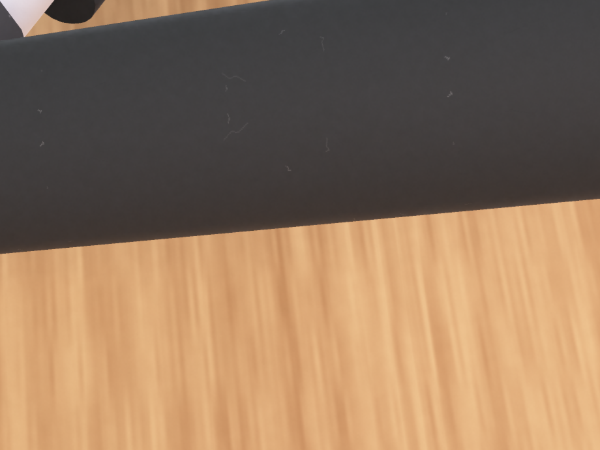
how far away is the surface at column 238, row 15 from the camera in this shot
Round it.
31 inches
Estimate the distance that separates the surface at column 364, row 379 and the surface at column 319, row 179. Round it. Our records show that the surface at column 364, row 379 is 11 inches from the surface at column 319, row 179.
11 inches
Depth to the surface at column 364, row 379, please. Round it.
41 inches
